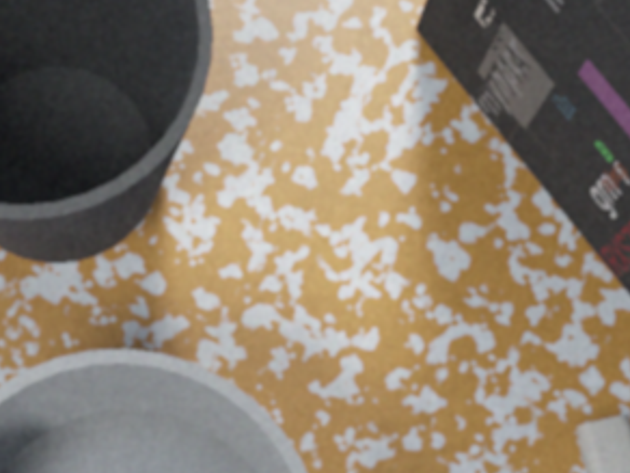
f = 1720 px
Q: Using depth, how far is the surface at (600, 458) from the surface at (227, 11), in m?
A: approx. 0.156 m
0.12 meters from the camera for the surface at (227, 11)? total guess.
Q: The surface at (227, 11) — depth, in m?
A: approx. 0.476 m
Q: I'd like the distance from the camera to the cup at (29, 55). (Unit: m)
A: approx. 0.455 m
